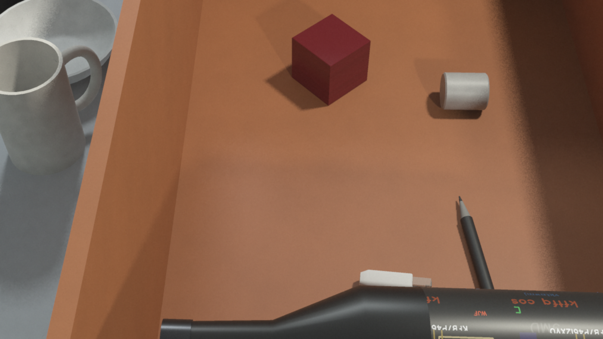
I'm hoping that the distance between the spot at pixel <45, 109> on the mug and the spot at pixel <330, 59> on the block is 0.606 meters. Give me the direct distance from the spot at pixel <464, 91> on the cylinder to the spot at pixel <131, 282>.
around 0.372 meters

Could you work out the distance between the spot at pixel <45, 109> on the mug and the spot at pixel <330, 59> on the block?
around 0.25 meters

